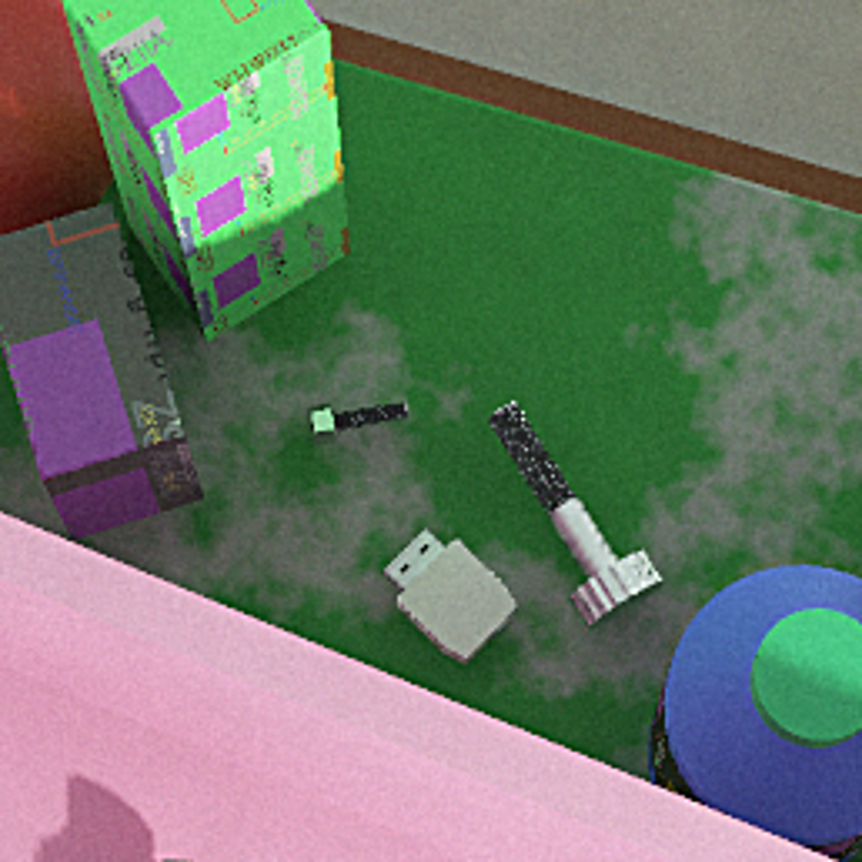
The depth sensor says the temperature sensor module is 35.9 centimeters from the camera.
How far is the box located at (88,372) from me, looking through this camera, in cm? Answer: 93
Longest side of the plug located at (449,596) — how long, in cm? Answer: 3.3
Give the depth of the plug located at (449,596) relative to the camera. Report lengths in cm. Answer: 98.1
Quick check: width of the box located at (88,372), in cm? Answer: 3.5
